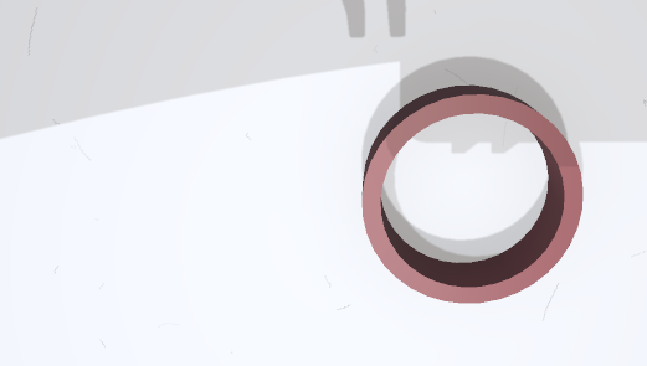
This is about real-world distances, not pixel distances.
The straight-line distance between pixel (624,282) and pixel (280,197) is 17 centimetres.
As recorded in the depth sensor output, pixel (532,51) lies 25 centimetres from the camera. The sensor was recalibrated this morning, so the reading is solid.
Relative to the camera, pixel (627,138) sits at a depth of 26 centimetres.
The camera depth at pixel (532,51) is 25 centimetres.
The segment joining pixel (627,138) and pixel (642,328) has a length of 10 centimetres.
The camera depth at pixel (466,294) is 26 centimetres.
